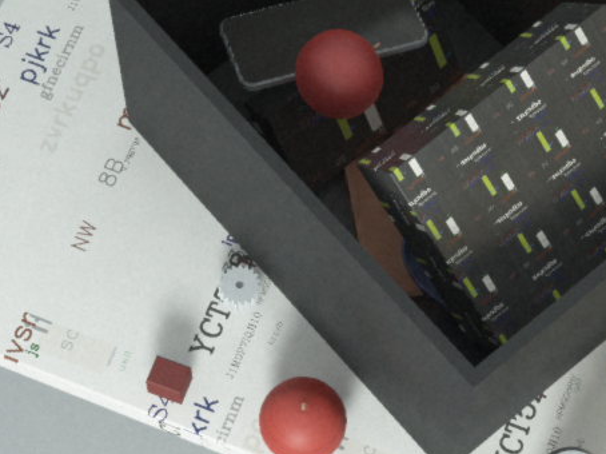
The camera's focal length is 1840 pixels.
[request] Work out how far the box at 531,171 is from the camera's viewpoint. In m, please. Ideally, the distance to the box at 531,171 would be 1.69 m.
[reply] 1.33
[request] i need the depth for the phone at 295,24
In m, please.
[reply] 1.46
